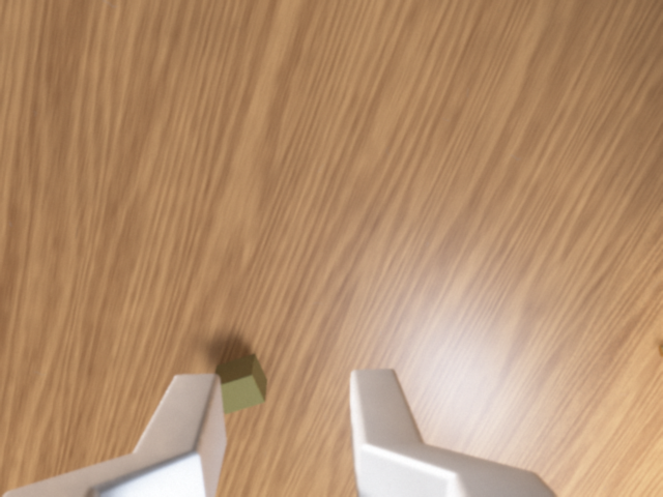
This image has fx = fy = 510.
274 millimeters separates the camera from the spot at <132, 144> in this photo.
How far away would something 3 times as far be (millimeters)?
822 millimeters.
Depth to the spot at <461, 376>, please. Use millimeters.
Roughly 342 millimeters.
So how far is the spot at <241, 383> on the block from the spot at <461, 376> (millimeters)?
Roughly 146 millimeters.
